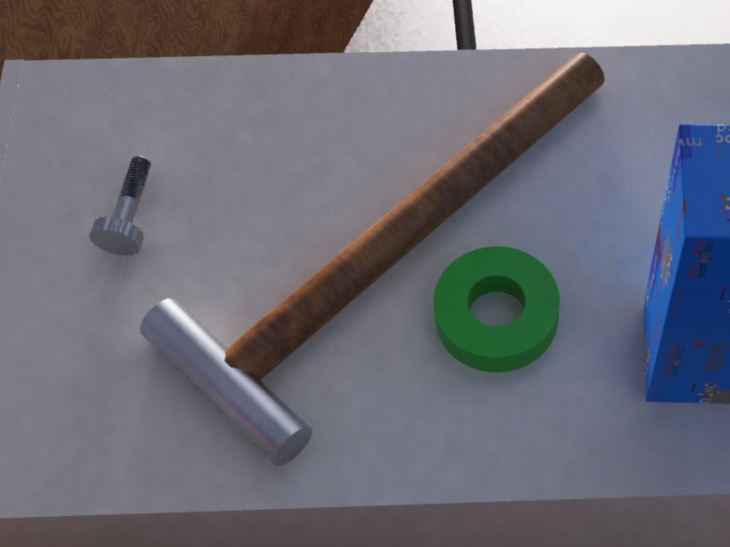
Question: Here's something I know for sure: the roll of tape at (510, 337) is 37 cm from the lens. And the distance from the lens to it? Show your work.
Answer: Depth = 37.0 cm, as given
Answer: 37.0 cm
